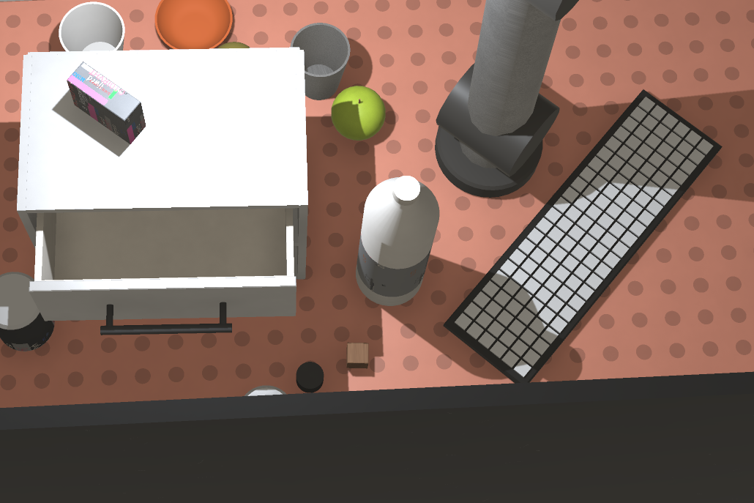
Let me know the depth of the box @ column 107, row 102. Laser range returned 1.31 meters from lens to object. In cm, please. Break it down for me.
Depth = 131.0 cm (as stated)
So the depth is 131.0 cm.
